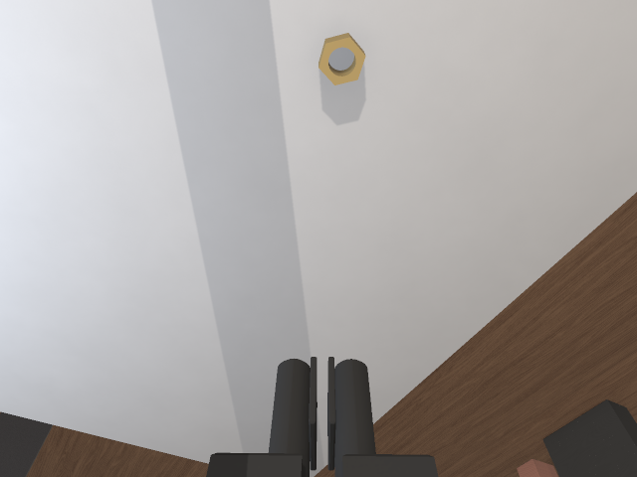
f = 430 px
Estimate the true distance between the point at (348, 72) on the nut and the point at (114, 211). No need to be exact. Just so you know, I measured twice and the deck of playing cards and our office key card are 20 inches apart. 8 inches
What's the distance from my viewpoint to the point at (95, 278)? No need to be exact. 15 inches
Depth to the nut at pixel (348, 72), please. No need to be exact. 11 inches
